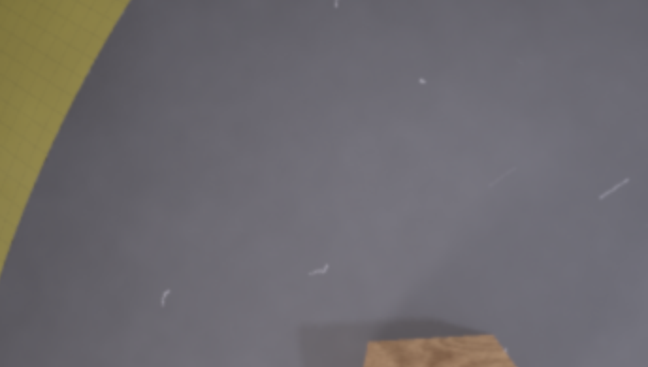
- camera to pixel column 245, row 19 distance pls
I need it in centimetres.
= 18.7
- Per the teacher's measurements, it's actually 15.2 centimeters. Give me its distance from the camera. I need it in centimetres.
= 15.2
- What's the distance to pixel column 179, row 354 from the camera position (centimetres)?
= 15.2
